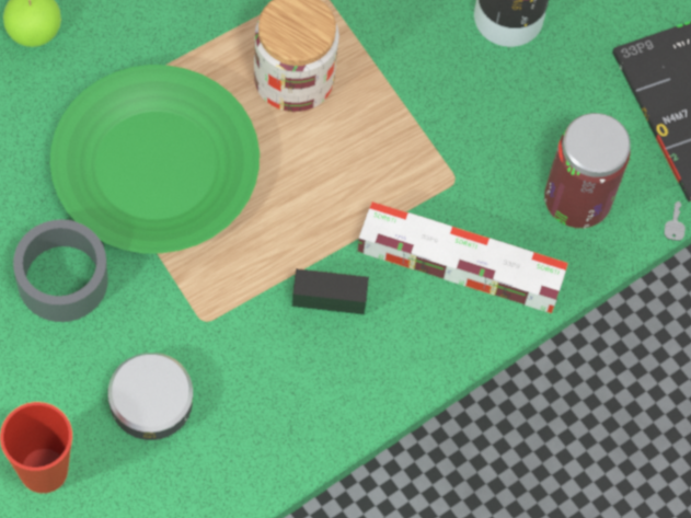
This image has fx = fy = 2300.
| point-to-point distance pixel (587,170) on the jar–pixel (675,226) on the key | 0.17 metres |
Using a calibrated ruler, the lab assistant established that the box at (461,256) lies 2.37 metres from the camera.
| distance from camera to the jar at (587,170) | 2.31 metres |
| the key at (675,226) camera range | 2.43 metres |
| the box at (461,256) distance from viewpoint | 2.37 metres |
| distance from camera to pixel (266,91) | 2.44 metres |
